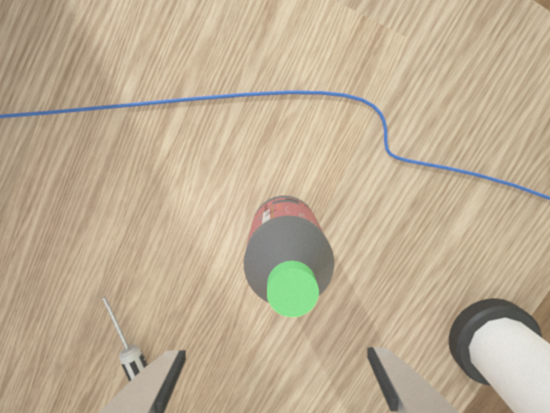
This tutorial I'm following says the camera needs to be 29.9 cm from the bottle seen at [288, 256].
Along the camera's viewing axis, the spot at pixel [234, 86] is 34.4 cm out.
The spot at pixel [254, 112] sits 34.9 cm from the camera.
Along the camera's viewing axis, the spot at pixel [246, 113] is 34.9 cm out.
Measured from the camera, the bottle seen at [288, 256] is 23.2 cm away.
